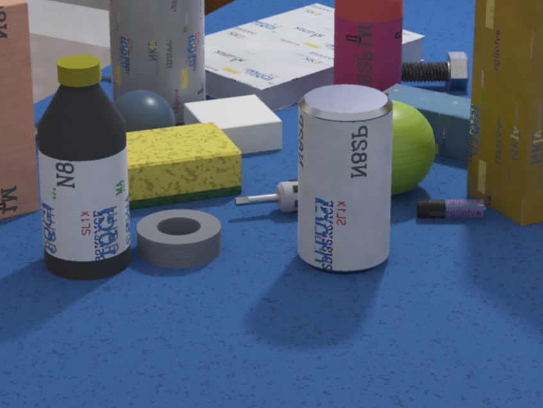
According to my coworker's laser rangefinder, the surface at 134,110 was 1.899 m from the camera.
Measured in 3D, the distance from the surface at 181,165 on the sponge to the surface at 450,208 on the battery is 0.276 m.
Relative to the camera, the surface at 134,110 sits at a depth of 1.899 m.
